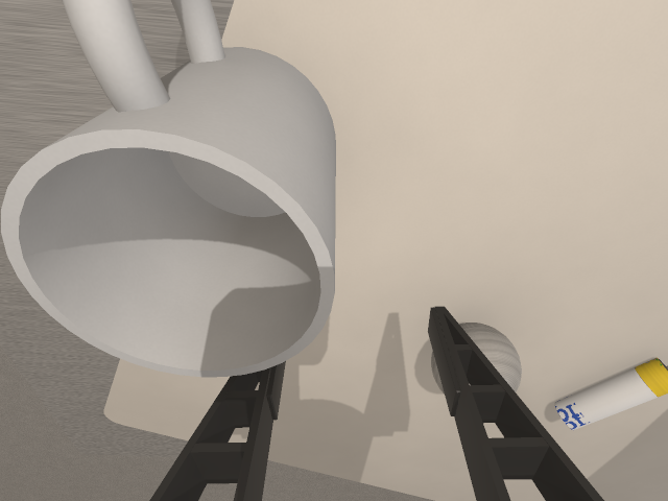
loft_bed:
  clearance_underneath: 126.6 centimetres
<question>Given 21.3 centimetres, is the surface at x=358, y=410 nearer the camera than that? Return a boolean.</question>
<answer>false</answer>
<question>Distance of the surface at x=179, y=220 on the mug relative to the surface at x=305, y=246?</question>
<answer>approx. 4.9 centimetres</answer>
